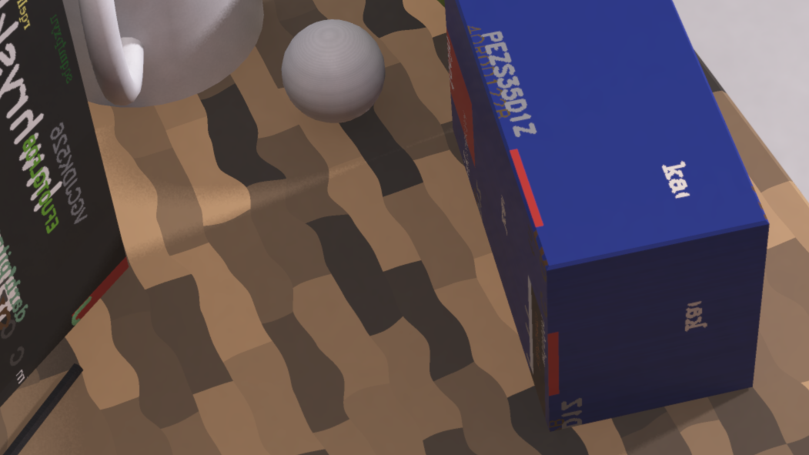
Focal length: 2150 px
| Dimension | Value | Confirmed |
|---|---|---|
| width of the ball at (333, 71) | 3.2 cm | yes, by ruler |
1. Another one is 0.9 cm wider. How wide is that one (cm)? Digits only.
4.1
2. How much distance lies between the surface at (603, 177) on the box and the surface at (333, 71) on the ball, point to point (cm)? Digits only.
12.7
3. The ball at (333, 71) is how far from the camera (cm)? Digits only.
66.6
